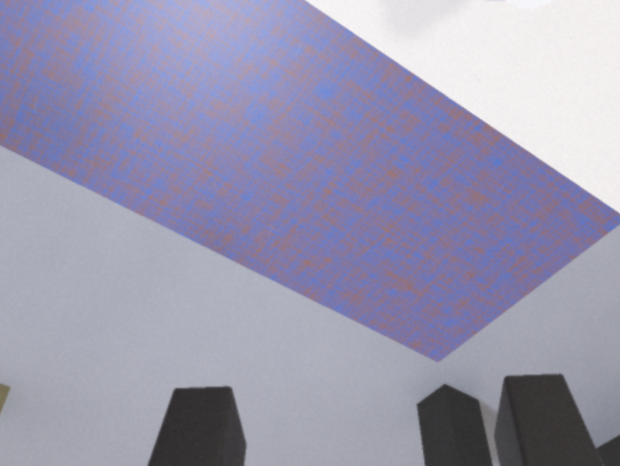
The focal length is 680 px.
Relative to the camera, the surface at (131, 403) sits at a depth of 228 cm.
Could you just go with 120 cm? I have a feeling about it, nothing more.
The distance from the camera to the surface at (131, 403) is 228 cm.
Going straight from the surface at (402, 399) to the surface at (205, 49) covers 195.8 cm.
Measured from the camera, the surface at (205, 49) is 48.1 cm away.
